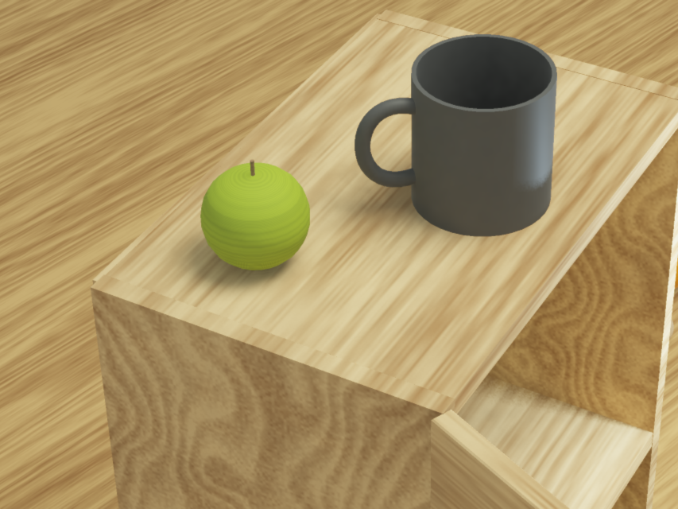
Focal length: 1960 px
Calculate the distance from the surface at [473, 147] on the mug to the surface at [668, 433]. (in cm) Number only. 86
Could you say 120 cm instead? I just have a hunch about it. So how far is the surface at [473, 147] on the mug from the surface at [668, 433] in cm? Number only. 86
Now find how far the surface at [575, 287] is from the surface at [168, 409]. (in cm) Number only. 38.5
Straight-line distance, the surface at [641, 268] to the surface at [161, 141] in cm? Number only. 107.3
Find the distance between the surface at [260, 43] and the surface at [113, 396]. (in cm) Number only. 139.1
